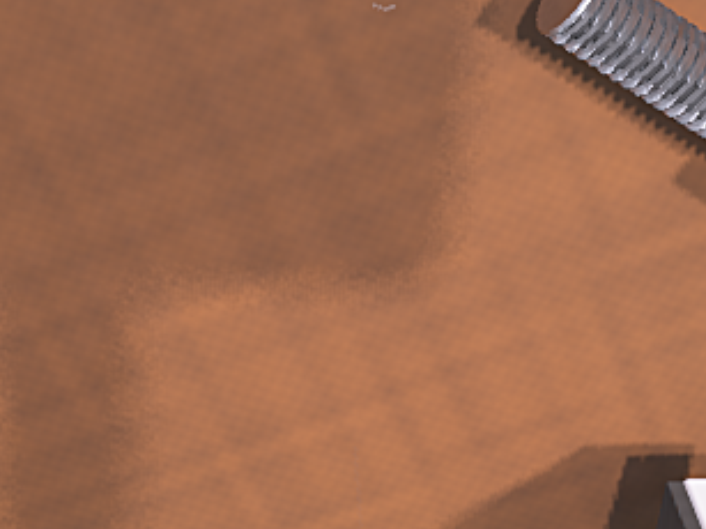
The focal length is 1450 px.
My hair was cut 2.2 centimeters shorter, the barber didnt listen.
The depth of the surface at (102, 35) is 13 centimeters.
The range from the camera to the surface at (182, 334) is 14.9 centimeters.
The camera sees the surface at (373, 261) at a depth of 14.6 centimeters.
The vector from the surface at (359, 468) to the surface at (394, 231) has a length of 3.1 centimeters.
